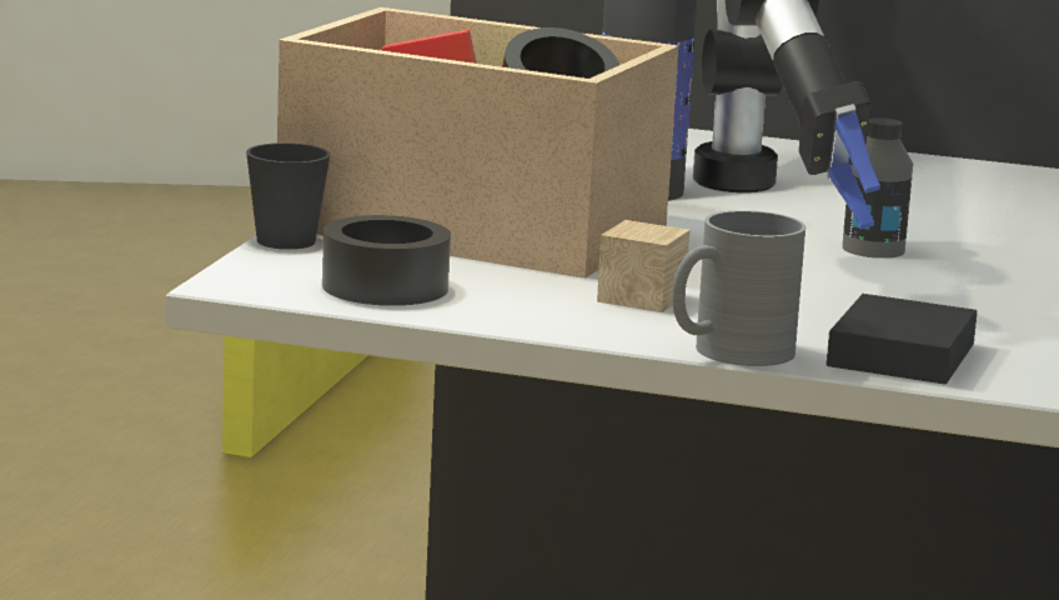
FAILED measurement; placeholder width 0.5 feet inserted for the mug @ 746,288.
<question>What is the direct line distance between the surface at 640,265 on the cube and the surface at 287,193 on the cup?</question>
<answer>1.1 feet</answer>
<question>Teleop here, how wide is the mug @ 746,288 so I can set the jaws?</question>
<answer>0.3 feet</answer>
